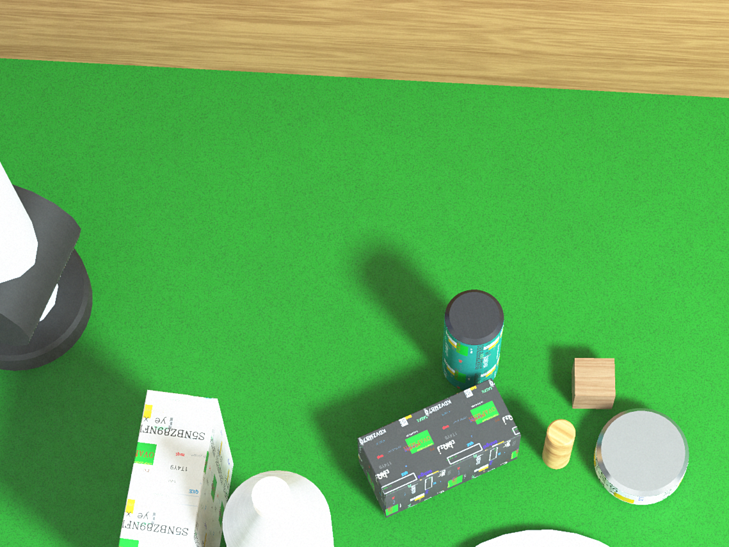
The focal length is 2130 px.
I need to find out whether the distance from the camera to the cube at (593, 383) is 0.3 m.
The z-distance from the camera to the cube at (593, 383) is 1.98 m.
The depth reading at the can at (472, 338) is 1.89 m.
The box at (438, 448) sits 1.92 m from the camera.
